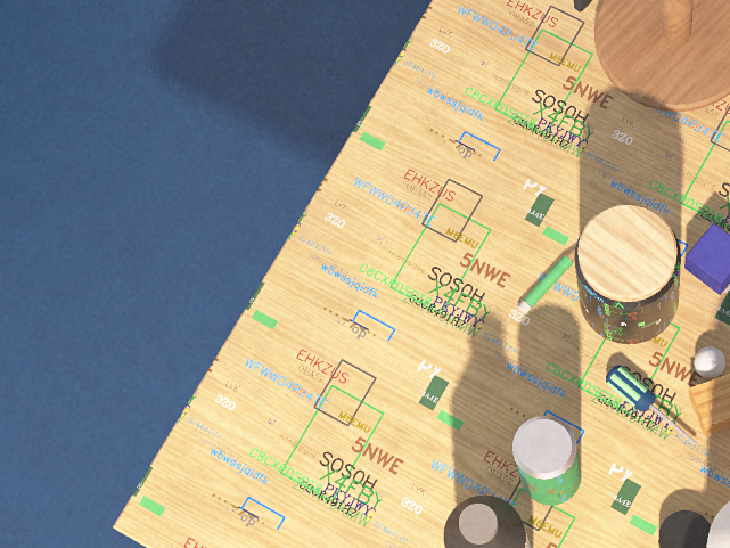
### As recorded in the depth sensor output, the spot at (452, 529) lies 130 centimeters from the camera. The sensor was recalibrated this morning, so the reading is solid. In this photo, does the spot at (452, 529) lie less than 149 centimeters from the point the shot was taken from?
yes

